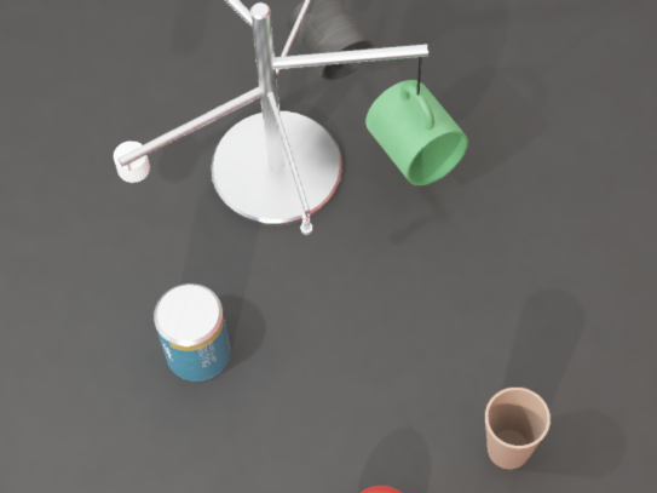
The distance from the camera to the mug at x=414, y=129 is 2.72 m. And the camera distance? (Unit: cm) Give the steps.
Depth ~ 272.0 cm, as given
There's nothing to calculate: the depth is 272.0 cm.
